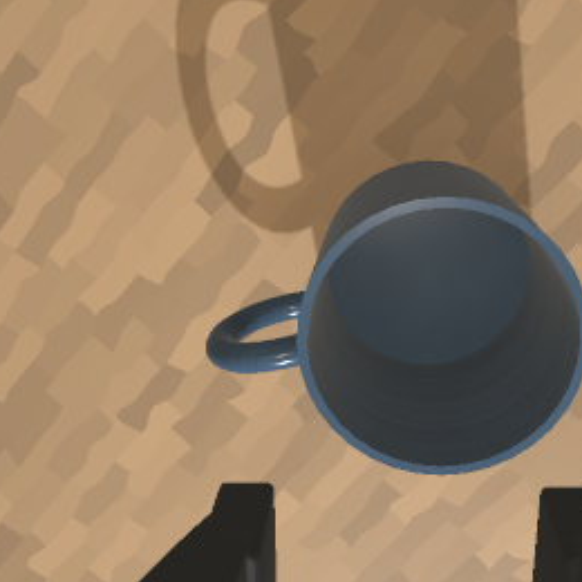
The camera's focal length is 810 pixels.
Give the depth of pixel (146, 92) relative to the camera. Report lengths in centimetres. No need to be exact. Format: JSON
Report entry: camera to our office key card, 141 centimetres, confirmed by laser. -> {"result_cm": 31}
